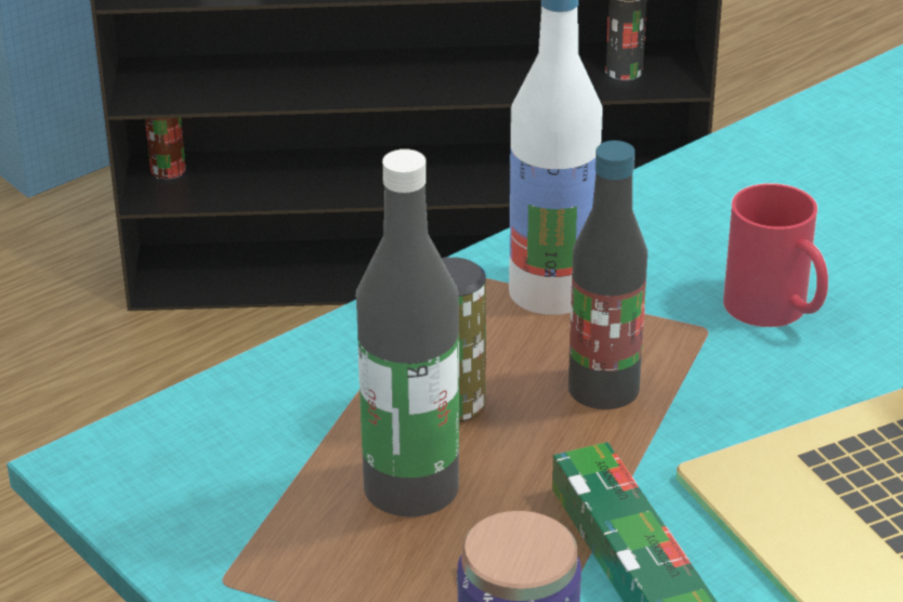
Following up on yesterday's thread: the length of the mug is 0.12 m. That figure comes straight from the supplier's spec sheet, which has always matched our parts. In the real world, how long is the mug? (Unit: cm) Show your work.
True span ≈ 12.0 cm (your figure)
There's nothing to calculate: the length is 12.0 cm.
